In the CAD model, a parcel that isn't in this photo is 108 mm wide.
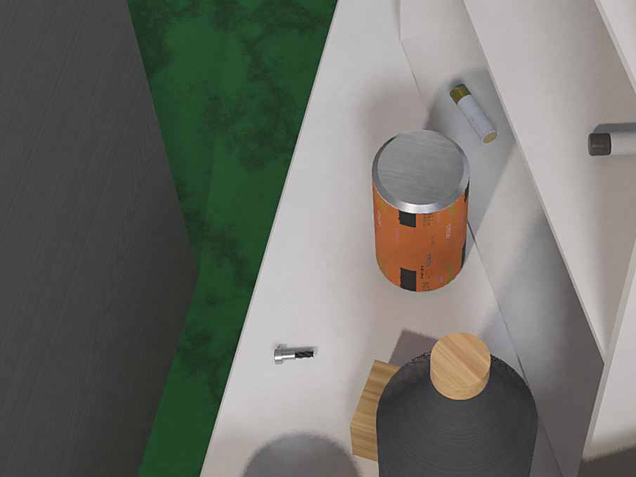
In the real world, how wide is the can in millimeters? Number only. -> 64
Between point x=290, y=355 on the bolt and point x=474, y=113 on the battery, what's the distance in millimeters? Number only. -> 238
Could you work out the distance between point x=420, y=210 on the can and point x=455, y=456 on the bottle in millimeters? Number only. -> 267
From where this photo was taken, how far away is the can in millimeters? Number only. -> 1051
